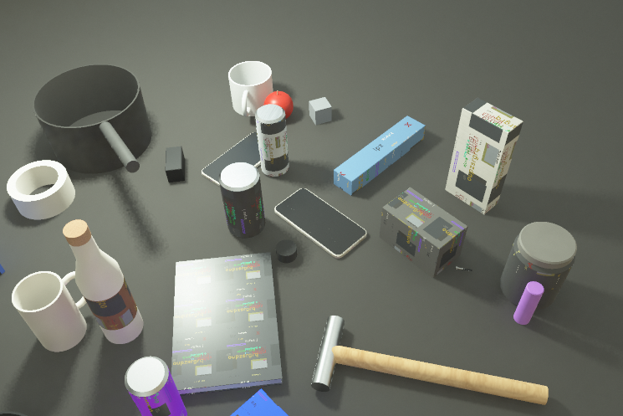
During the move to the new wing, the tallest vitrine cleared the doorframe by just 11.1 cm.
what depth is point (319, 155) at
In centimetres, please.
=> around 115 cm
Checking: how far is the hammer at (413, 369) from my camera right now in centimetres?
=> around 81 cm
